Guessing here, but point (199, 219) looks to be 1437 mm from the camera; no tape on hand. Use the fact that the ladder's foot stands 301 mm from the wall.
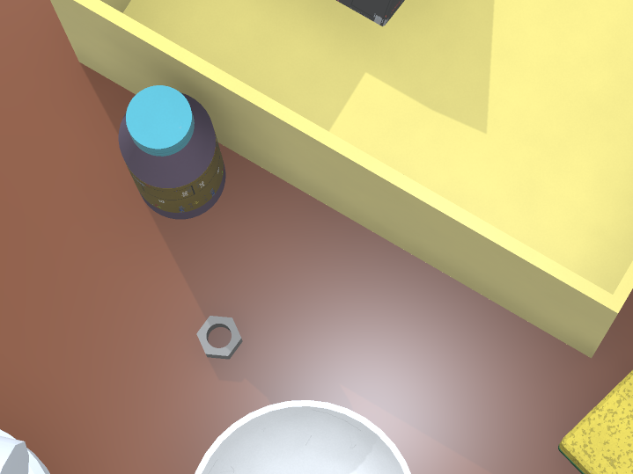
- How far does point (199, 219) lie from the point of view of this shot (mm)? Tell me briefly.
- About 1052 mm from the camera.
